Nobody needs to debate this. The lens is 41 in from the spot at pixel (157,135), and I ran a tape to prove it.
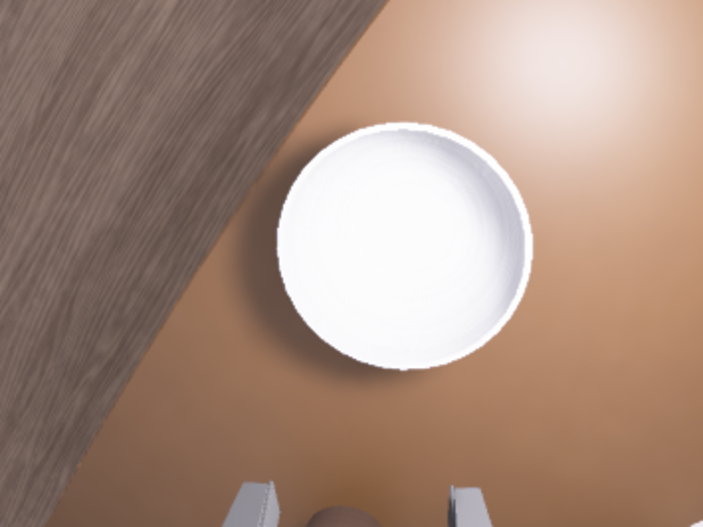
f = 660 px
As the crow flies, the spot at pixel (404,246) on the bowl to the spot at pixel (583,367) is 5 in.
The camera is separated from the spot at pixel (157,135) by 41 in.
